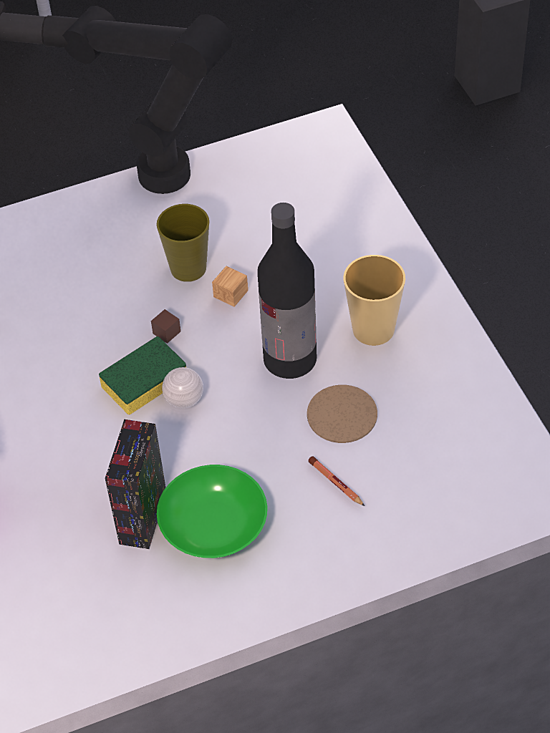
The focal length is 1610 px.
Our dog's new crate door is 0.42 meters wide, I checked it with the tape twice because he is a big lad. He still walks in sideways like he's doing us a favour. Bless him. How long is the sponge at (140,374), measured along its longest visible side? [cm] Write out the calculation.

Distance ≈ 224.9 cm
Opposite edges: (110, 396), (175, 353)
Size in pixels = √((175 − 110)² + (396 − 353)²) = 78 px
True size = distance × size in pixels ÷ focal length = 224.9 × 78 ÷ 1610 = 10.9 cm
